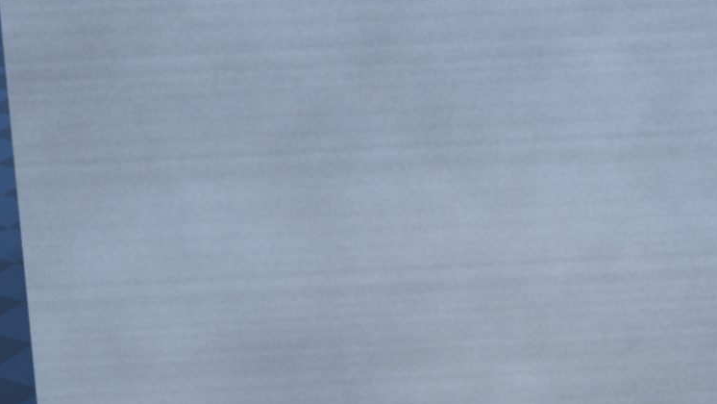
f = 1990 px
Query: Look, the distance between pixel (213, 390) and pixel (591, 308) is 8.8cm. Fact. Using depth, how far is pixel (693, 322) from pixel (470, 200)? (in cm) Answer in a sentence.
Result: I get 6.1cm.
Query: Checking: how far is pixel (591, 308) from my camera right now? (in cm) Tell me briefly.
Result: Depth: 45.4cm.
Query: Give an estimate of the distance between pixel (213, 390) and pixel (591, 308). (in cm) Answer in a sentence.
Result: No need to estimate: it's 8.8cm.
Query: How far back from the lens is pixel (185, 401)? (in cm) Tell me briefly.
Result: 45.5cm.
